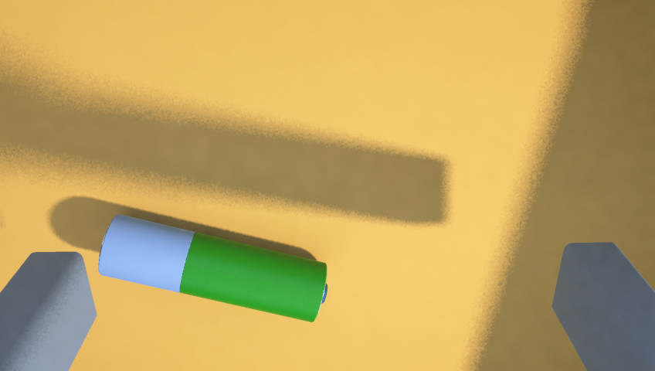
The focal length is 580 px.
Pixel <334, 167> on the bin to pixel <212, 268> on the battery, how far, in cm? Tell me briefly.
Somewhere around 3.5 centimeters.
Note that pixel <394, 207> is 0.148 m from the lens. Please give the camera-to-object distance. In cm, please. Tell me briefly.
It's 14.8 centimeters.
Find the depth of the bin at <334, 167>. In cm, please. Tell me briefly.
The camera is 14.3 centimeters from the bin at <334, 167>.
